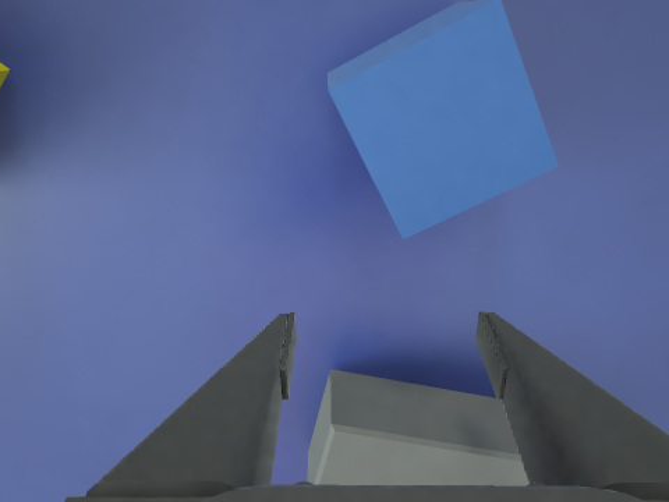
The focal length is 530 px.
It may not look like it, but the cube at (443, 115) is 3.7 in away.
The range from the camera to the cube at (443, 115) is 3.7 in.
